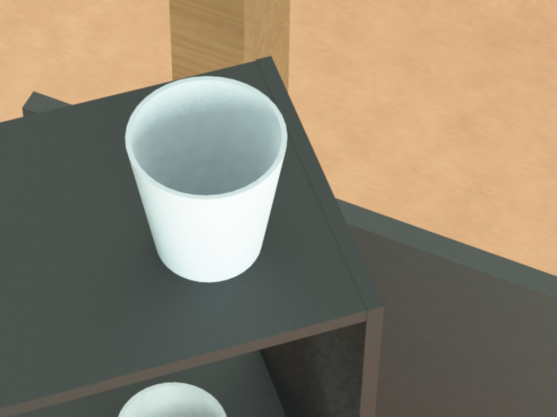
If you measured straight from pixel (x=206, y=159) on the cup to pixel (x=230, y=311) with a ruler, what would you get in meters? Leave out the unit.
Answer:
0.09
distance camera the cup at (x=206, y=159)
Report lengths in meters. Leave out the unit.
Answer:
1.28
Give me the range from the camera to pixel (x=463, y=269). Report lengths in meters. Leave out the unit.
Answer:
1.69
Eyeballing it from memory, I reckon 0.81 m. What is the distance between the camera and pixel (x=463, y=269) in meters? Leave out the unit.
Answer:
1.69
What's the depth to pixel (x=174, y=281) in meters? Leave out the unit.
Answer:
1.27
